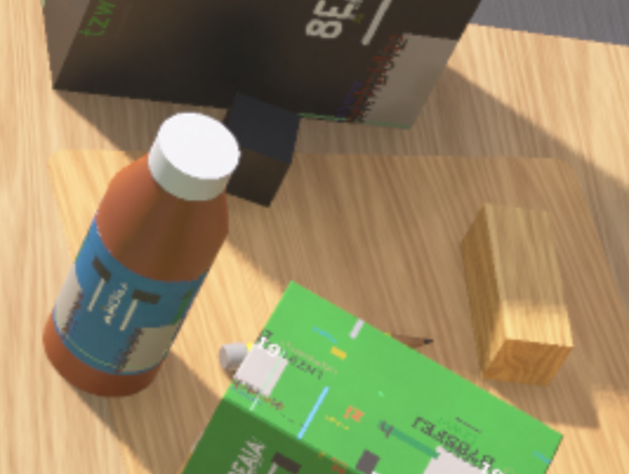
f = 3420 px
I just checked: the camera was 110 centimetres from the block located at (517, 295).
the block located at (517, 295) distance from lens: 110 centimetres.
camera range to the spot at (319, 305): 90.3 centimetres.
